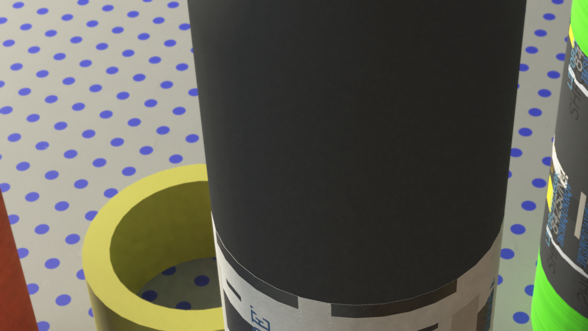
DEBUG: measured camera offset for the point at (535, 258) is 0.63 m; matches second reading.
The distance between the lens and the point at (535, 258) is 0.63 m.
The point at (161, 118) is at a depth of 0.73 m.
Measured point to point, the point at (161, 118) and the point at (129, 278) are 0.15 m apart.
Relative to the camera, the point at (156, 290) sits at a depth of 0.62 m.
